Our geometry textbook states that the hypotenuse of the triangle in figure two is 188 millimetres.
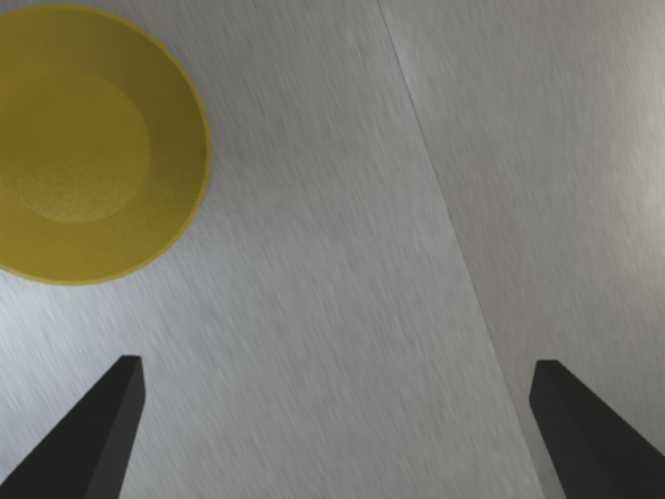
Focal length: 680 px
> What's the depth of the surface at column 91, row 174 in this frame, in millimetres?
417
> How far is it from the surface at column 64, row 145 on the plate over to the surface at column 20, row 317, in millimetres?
113
